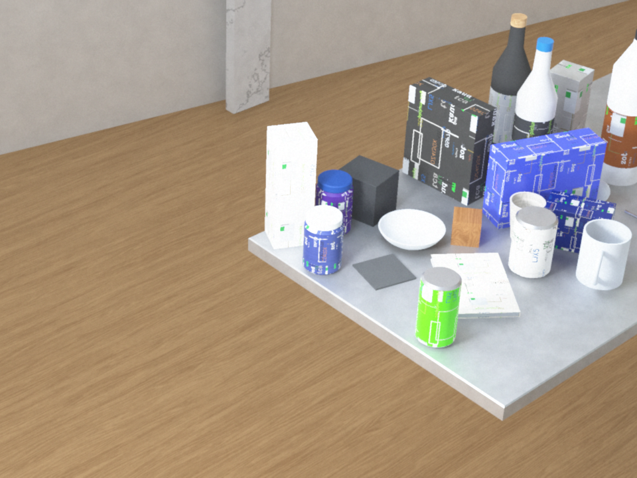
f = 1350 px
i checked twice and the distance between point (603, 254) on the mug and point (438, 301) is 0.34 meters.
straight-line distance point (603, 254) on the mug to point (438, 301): 0.34 meters
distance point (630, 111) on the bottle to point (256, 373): 1.35 meters
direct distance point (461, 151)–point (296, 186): 0.35 meters
